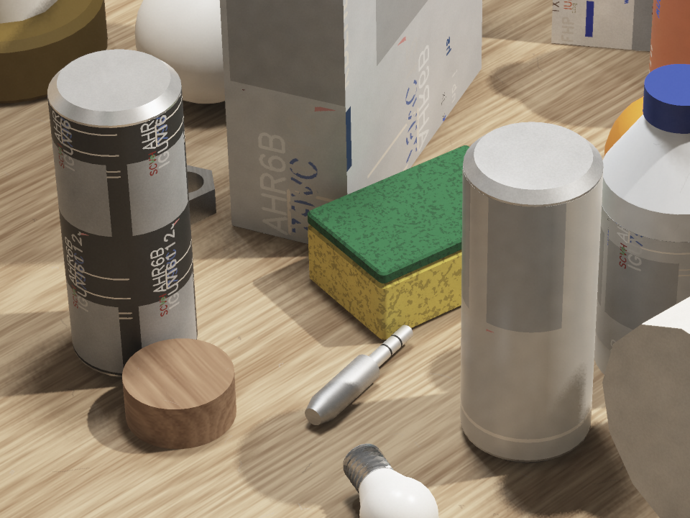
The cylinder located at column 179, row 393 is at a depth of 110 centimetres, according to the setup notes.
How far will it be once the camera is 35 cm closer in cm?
75 cm

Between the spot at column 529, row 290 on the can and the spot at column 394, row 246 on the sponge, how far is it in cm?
roughly 12.8 cm

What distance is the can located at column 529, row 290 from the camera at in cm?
roughly 103.5 cm

